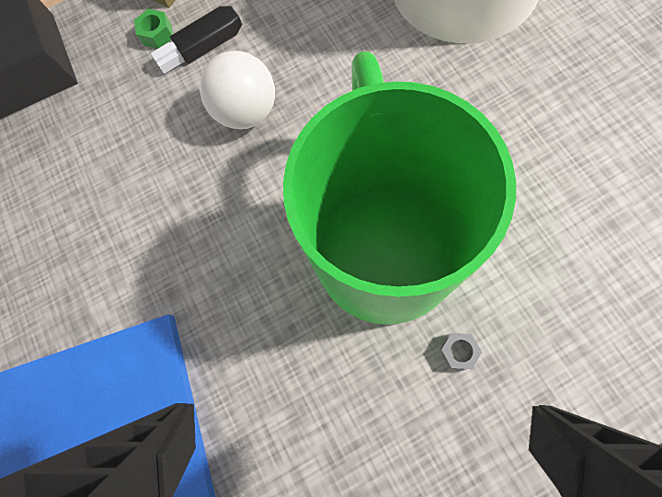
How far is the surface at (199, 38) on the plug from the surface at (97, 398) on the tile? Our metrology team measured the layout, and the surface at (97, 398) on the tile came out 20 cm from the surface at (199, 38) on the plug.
20 cm.
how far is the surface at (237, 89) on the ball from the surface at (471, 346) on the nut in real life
16.4 cm.
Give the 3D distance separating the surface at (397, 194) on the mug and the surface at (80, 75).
20.6 cm.
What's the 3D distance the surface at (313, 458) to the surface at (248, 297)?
8.2 cm.
